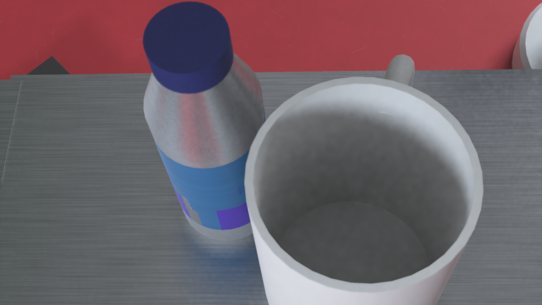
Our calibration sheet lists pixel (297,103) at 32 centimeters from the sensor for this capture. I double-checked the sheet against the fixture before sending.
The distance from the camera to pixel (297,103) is 32 centimeters.
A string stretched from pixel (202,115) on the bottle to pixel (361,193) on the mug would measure 14 centimeters.
